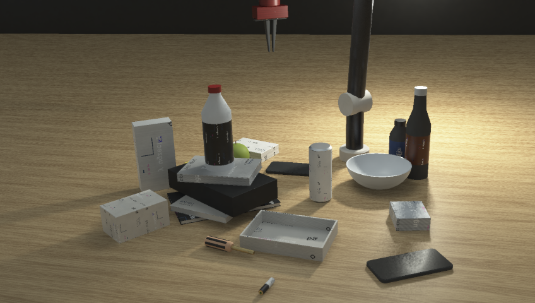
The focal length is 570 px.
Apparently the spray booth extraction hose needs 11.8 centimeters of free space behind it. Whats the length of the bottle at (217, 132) Looks like 19.7 centimeters.
